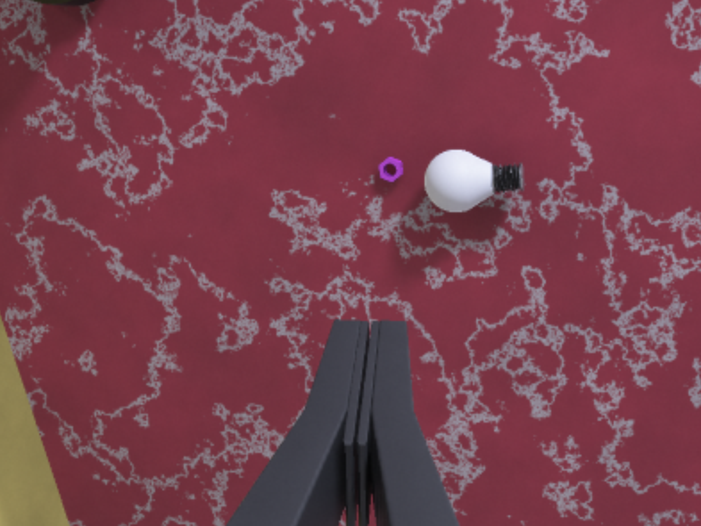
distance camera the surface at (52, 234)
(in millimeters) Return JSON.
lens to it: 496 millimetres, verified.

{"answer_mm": 496}

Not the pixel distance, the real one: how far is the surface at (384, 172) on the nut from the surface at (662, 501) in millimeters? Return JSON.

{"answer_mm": 267}

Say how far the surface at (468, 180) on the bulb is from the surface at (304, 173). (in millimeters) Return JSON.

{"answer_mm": 113}

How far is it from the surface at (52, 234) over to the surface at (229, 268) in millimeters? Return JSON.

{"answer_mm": 132}

